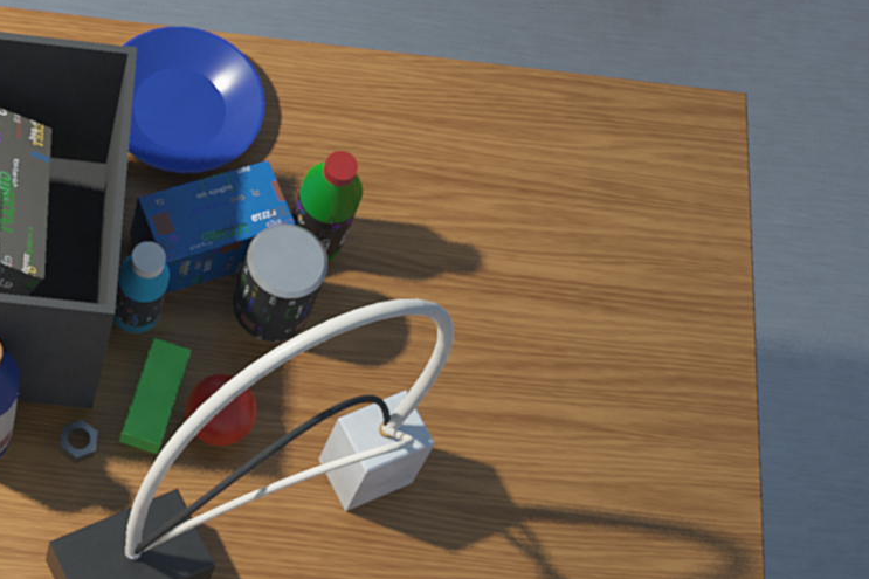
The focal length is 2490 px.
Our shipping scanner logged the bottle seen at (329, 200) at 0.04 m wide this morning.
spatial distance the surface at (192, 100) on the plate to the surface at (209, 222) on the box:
0.13 m
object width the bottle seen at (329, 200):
0.04 m
